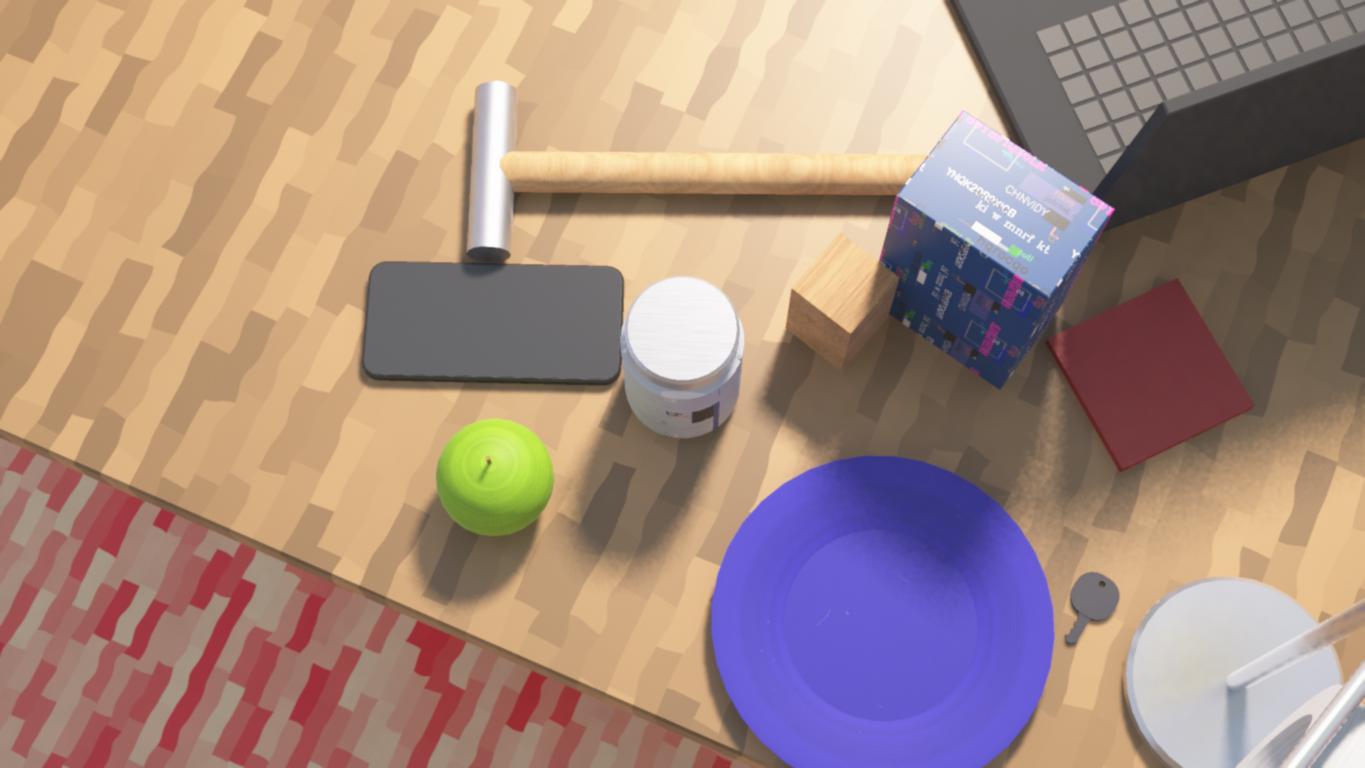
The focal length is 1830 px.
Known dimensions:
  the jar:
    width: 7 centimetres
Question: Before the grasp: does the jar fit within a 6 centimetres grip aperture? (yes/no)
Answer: no

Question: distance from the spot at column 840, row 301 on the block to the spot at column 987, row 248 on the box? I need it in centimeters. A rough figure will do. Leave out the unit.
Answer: 12

